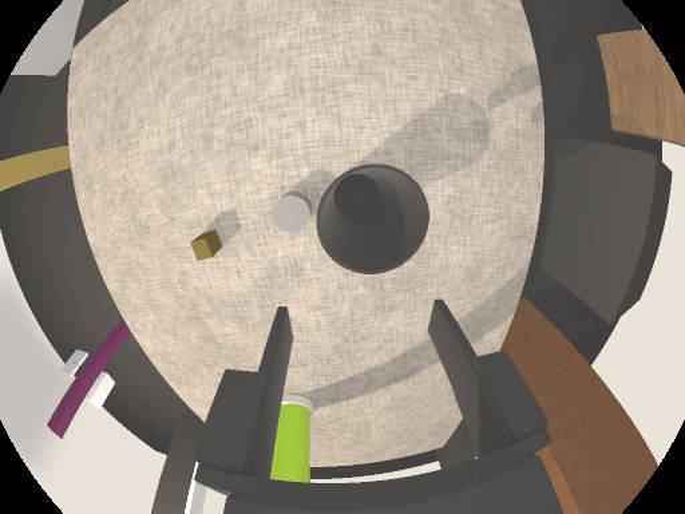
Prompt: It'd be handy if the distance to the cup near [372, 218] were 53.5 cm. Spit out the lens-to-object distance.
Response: Around 26.9 cm.

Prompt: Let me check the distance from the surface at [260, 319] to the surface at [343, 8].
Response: approx 44.4 cm

